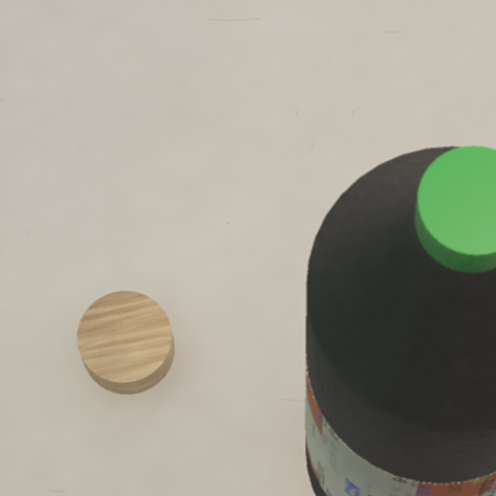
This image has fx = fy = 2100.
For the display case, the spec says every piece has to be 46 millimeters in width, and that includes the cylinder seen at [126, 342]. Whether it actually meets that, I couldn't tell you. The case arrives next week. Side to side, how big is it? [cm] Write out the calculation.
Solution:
Distance from the camera ≈ 83.2 cm
Endpoints: (82, 357), (171, 327)
Size in pixels = √((171 - 82)² + (357 - 327)²) = 94 px
Physical size = distance from the camera · size in pixels / focal length = 83.2 · 94 / 2100 = 3.7 cm
